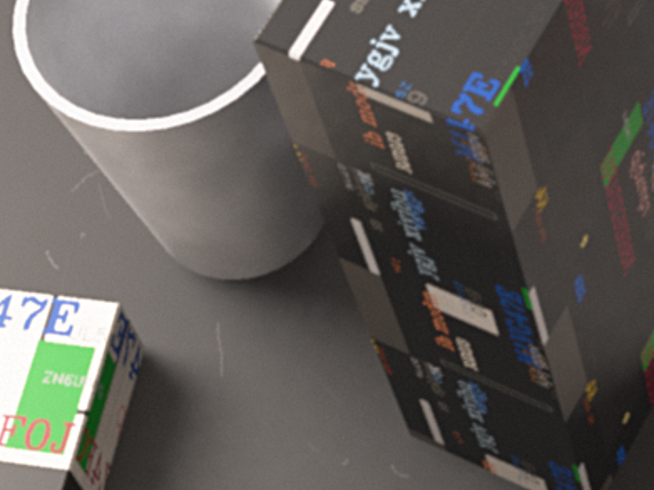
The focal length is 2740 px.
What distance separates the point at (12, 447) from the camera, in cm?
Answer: 76.7 centimeters
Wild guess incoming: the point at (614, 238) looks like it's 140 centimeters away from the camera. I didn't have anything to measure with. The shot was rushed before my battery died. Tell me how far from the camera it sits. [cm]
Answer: 67.9 centimeters
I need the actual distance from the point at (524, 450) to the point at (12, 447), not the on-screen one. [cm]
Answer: 14.2 centimeters
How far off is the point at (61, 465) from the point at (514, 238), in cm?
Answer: 19.5 centimeters
